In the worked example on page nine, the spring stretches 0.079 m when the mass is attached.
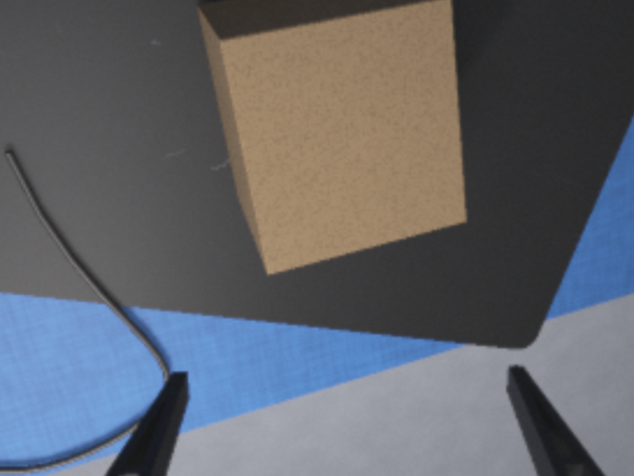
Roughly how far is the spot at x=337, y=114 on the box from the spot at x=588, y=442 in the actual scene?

Around 1.528 m.

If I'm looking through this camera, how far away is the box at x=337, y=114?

Around 0.326 m.

